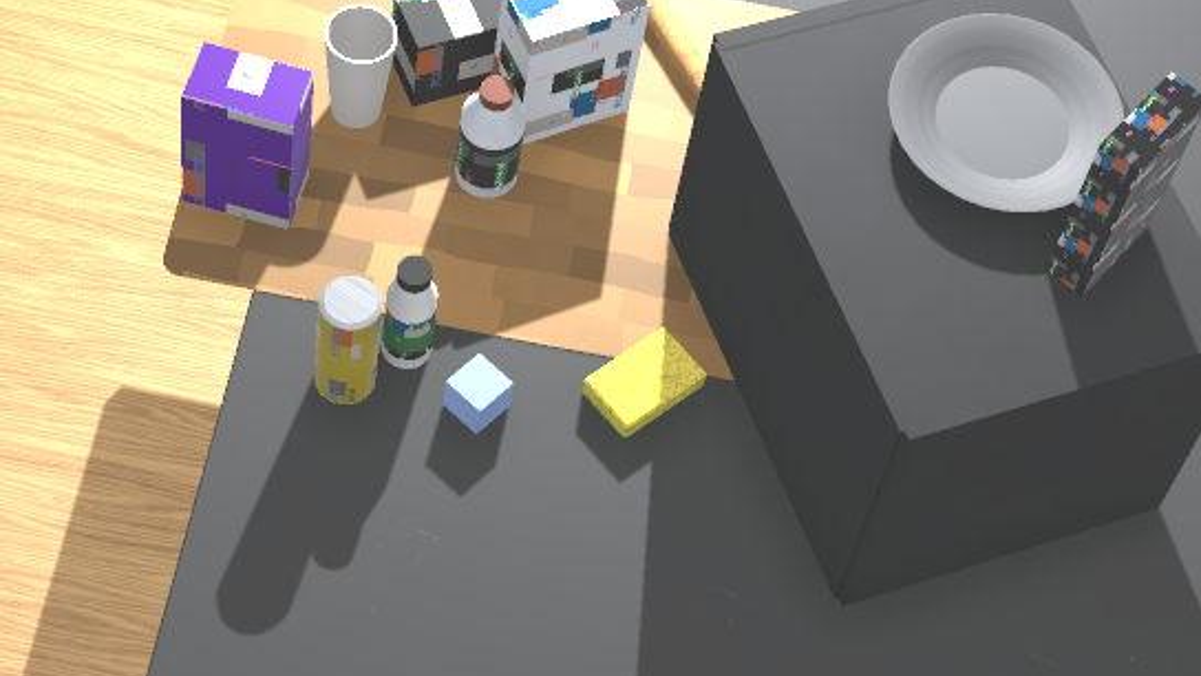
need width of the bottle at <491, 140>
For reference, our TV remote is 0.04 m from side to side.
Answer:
Approx. 0.05 m
